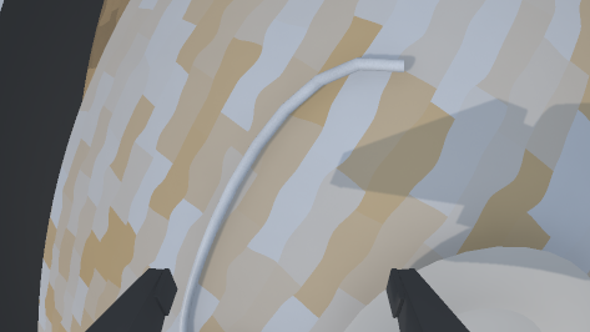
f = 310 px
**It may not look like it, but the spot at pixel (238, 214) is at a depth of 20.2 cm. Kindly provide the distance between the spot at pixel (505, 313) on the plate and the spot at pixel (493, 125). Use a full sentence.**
A string stretched from the spot at pixel (505, 313) on the plate to the spot at pixel (493, 125) would measure 11 cm.

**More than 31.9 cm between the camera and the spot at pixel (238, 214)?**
No

